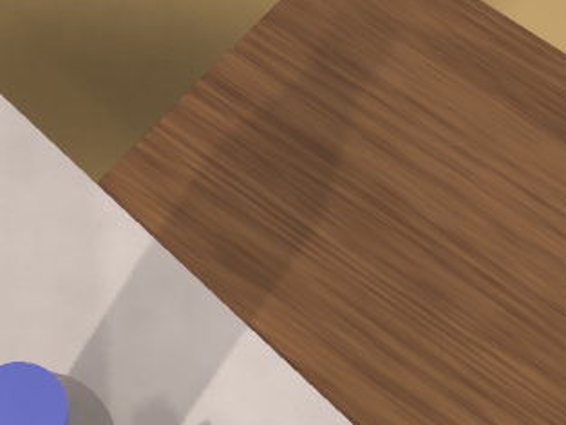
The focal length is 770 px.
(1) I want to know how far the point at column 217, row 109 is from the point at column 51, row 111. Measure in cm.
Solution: 92
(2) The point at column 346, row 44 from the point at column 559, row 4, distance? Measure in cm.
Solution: 138
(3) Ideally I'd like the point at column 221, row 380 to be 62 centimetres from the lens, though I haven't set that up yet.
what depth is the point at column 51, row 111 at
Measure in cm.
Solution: 138
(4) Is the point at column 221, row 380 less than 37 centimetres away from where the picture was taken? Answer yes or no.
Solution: no
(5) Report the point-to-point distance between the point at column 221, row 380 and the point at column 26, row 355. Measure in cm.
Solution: 11
